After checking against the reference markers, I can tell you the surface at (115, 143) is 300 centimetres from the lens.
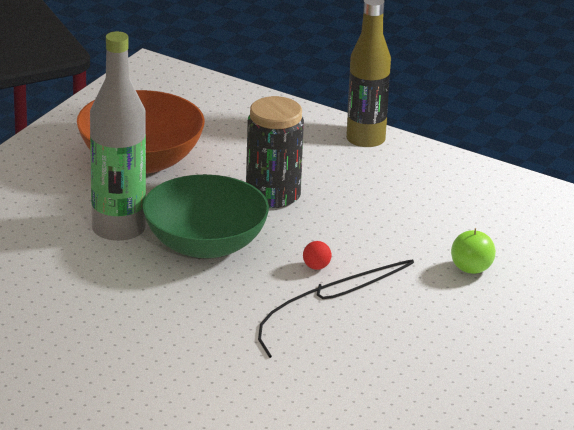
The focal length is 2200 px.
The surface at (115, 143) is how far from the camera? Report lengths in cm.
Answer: 300 centimetres.
